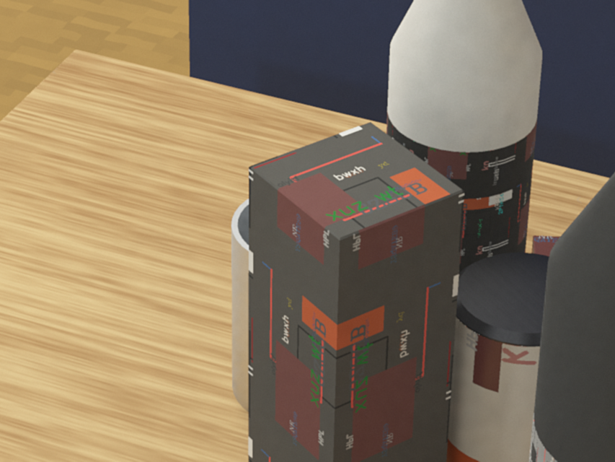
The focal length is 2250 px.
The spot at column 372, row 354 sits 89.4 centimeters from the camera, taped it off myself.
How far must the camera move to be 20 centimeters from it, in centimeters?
69.4 centimeters
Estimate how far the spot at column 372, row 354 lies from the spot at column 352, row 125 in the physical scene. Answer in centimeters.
34.7 centimeters
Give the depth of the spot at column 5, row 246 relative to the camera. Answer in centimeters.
112.4 centimeters
